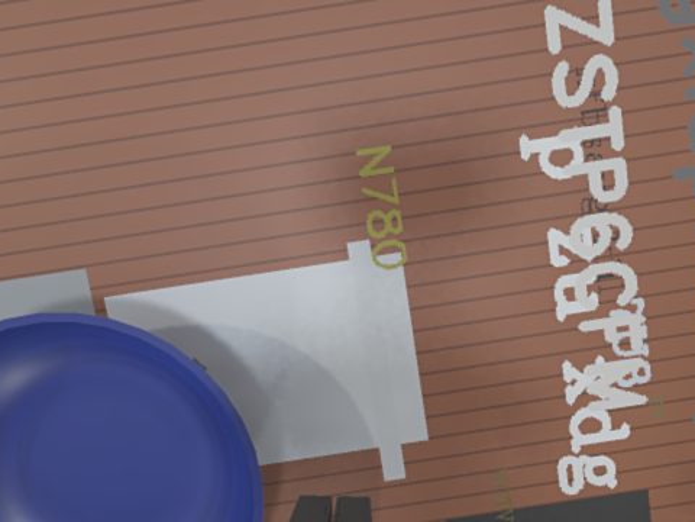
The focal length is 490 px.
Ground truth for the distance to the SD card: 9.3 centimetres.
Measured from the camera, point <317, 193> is 18 centimetres away.
